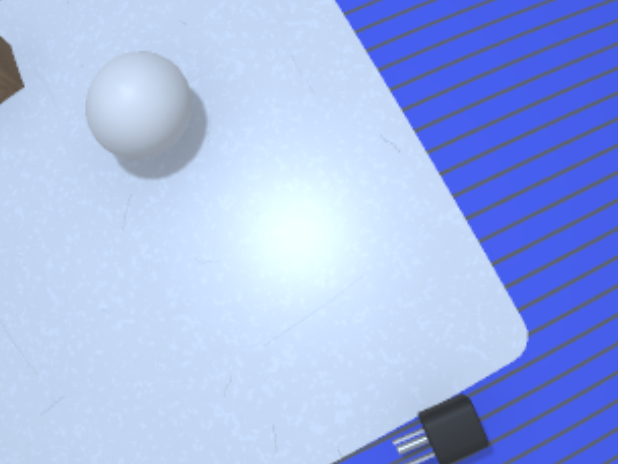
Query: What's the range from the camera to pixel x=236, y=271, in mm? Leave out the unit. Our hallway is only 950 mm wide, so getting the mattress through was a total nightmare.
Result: 332
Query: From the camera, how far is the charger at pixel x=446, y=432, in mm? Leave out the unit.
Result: 276
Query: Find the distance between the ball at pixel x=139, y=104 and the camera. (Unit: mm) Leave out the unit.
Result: 298
